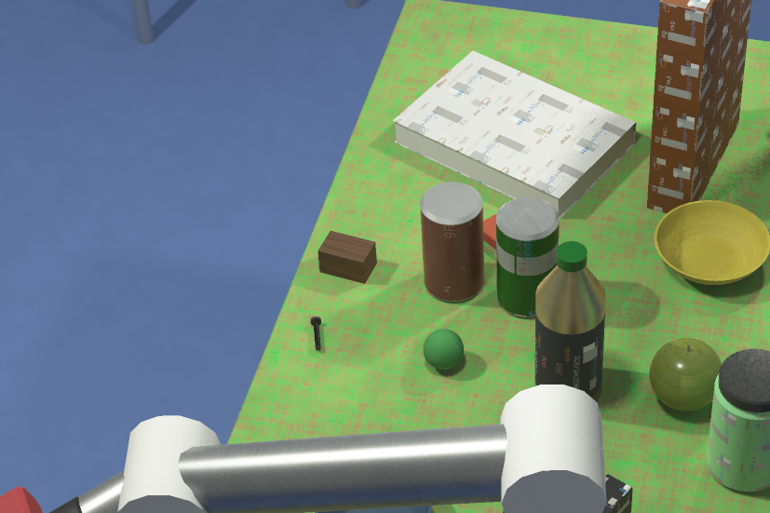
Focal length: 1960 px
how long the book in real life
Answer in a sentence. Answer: The longest visible dimension of the book is 0.24 m.
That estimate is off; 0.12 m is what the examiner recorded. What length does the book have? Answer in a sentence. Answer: The true length of the book, not its pixel size, is 0.12 m.
